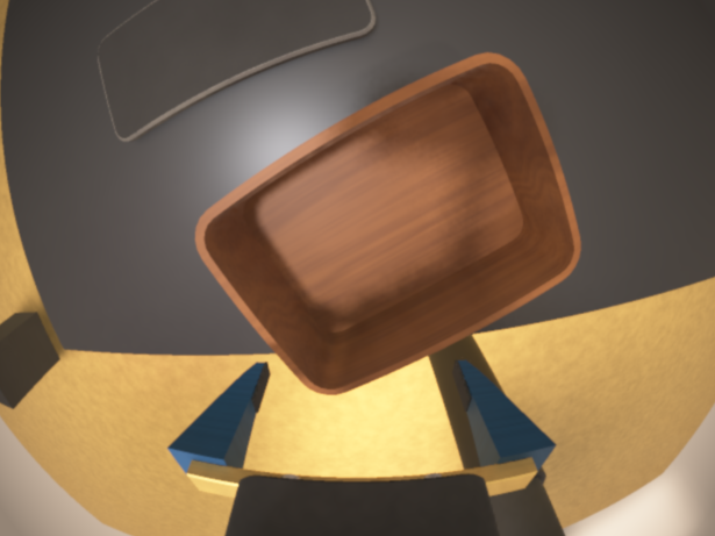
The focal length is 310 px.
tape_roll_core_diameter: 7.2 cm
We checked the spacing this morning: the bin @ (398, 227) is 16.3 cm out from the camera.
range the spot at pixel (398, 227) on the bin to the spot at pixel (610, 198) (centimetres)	15.1
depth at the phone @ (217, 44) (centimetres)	11.9
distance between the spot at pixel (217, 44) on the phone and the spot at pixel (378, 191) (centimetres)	11.4
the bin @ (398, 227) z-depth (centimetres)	16.3
